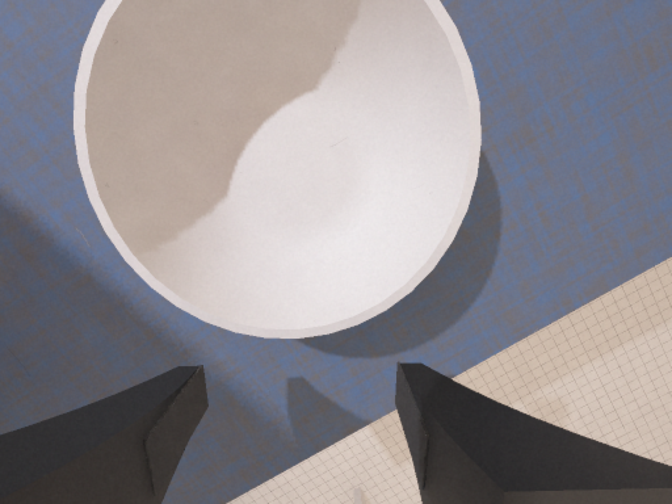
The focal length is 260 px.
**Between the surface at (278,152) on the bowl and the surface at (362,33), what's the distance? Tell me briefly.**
4.6 centimeters or so.

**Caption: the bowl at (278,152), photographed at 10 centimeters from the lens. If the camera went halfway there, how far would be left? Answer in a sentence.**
Going by the figure you gave, it's 5 centimeters.

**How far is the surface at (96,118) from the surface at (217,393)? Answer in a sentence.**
I get 11.5 centimeters.

